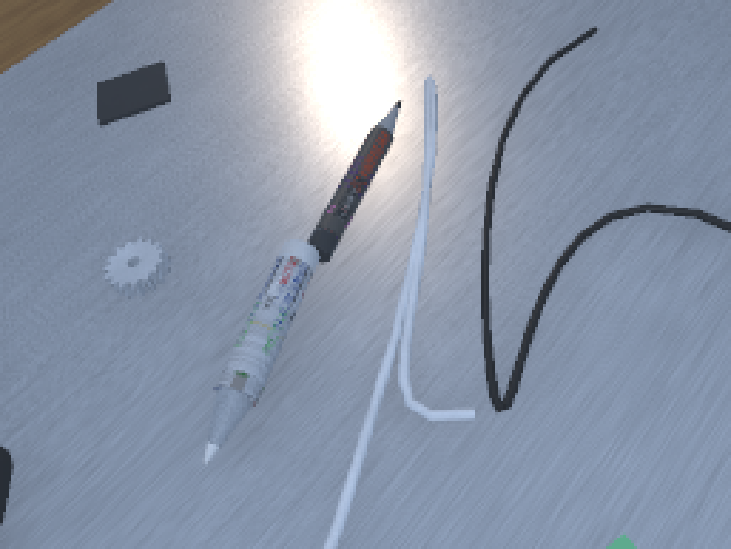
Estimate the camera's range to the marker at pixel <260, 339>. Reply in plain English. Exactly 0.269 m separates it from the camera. It's 0.269 m away.
